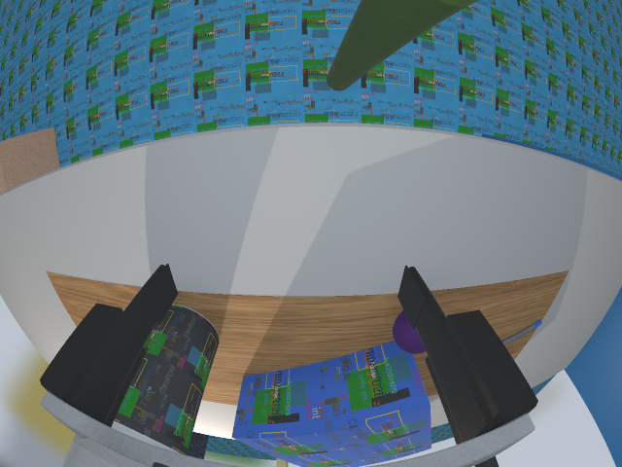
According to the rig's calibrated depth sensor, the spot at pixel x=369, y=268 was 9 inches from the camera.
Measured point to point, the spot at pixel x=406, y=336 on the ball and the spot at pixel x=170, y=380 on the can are 8.9 inches apart.
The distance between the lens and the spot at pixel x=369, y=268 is 9 inches.
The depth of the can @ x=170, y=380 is 6.5 inches.
